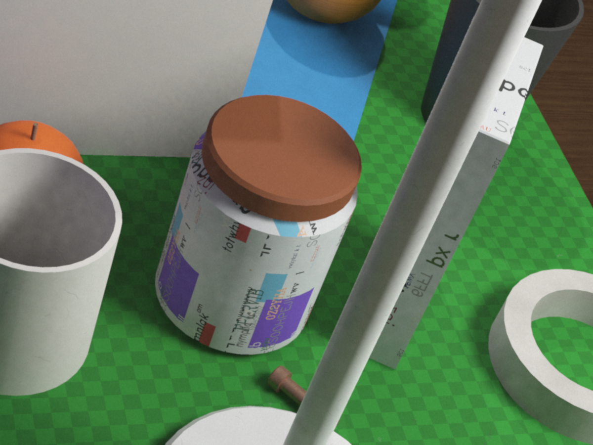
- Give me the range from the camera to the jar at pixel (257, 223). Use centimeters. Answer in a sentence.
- Measured from the camera, the jar at pixel (257, 223) is 65.3 cm away.
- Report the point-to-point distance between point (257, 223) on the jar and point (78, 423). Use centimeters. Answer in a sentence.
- In the real scene, point (257, 223) on the jar and point (78, 423) are separated by 12.9 cm, point to point.
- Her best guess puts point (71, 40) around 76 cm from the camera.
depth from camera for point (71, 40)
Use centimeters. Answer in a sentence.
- In camera coordinates, point (71, 40) has a depth of 73.4 cm.
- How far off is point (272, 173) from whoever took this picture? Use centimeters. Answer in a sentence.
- Seen from the camera, point (272, 173) lies at a depth of 65.4 cm.
